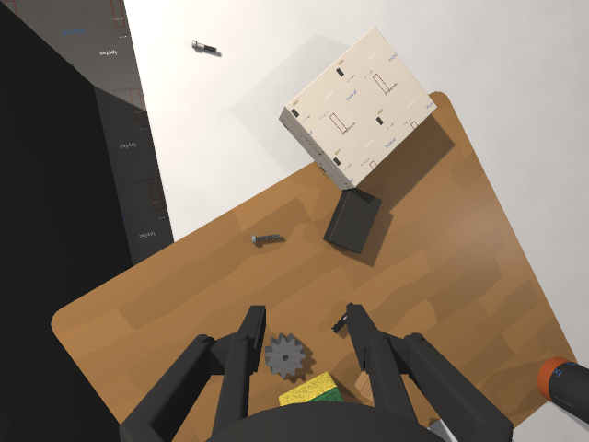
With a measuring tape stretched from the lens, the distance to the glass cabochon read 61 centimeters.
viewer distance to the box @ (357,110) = 31 centimeters
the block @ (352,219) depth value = 34 centimeters
